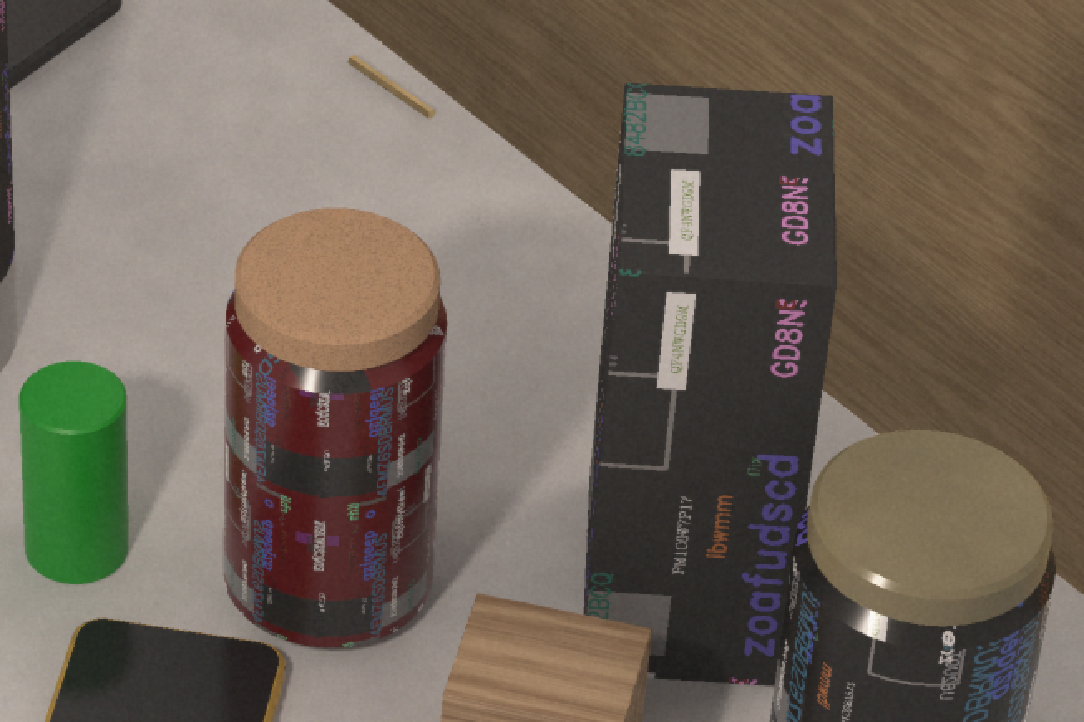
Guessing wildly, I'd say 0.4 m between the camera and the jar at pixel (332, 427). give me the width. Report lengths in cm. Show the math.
Depth ≈ 136.0 cm
Endpoints: (225, 424), (441, 430)
Span in pixels = sqrt((441 - 225)^2 + (430 - 424)^2) = 216 px
Focal length ≈ 4300 px
Actual span = depth * span in pixels / focal length = 136.0 * 216 / 4300 = 6.8 cm
